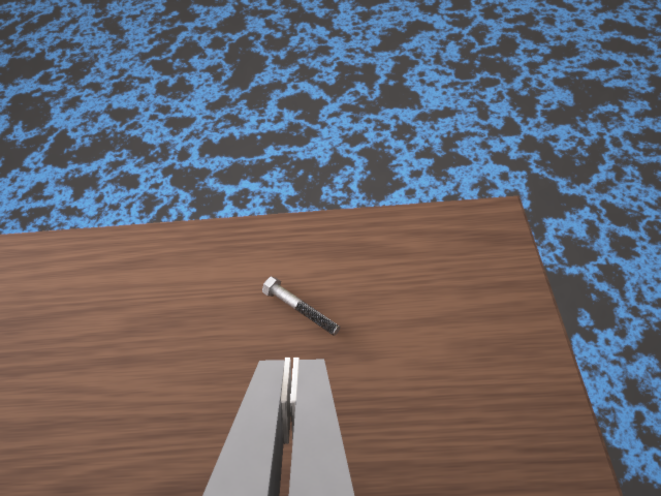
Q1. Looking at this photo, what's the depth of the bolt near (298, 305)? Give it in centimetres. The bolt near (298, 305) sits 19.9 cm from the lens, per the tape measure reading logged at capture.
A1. Depth: 19.9 centimeters.

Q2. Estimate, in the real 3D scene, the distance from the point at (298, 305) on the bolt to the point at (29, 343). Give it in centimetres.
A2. I get 11.8 centimeters.

